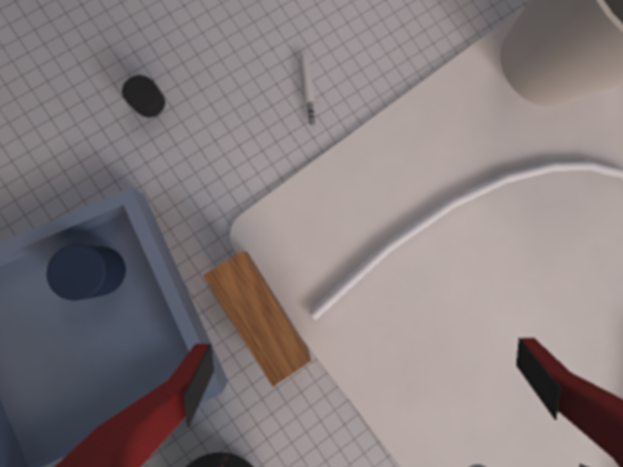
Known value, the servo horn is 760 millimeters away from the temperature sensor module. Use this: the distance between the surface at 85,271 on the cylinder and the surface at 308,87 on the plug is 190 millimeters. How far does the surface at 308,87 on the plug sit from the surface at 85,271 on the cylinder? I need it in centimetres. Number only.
19
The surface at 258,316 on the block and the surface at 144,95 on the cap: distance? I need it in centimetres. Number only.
16.5
